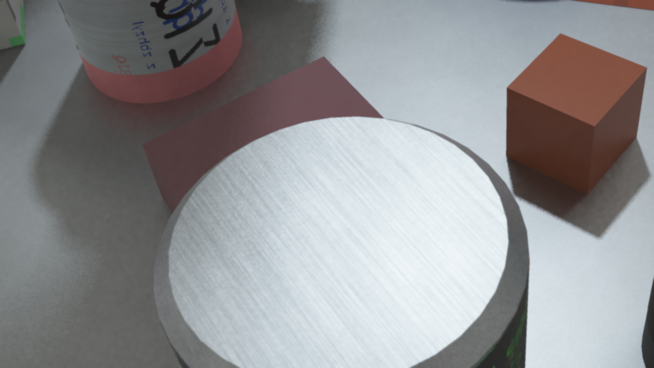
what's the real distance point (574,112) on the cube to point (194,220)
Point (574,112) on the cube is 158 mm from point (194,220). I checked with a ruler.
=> 158 mm
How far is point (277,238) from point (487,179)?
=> ~43 mm
